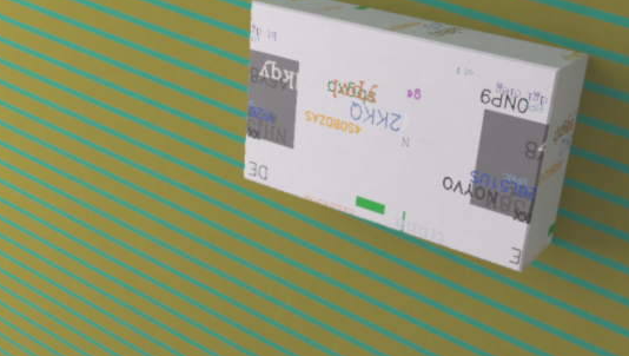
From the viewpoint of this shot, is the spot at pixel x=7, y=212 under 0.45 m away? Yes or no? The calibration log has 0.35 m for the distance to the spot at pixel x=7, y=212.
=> Yes
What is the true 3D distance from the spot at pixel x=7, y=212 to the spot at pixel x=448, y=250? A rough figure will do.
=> 0.2 m
